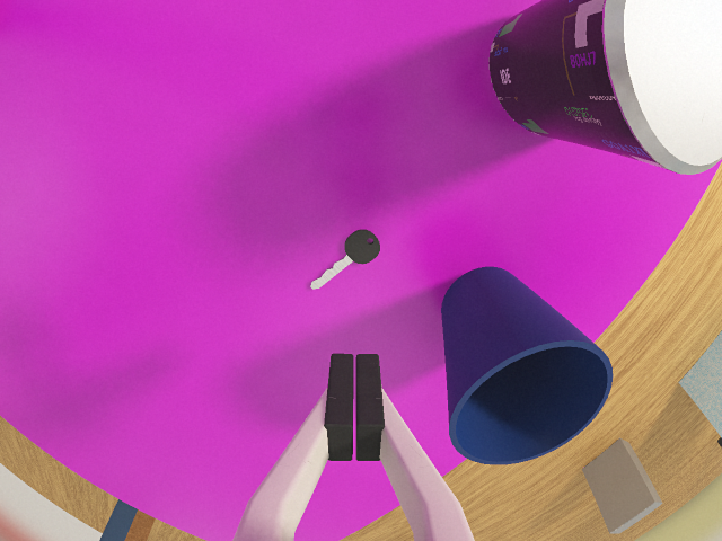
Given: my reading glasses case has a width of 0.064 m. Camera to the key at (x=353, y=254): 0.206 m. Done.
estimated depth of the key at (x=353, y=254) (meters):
0.206
